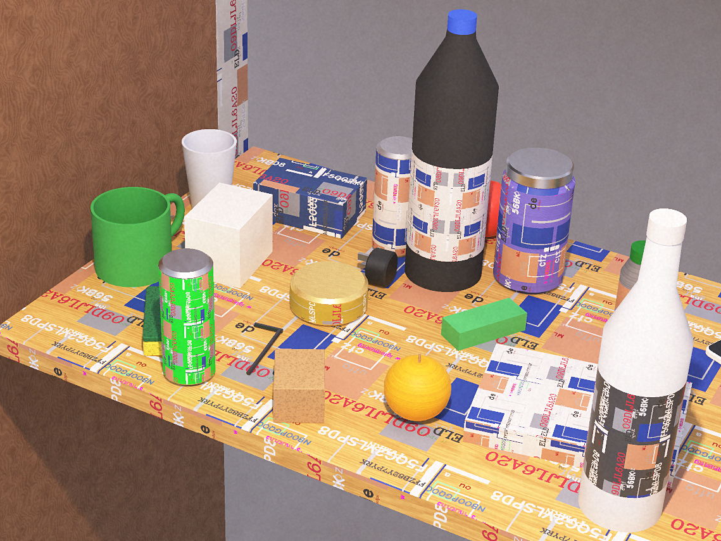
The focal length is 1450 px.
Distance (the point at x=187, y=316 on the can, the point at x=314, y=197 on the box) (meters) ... 0.3
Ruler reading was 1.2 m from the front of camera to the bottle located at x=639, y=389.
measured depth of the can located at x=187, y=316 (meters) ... 1.4
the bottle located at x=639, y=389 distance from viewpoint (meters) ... 1.2
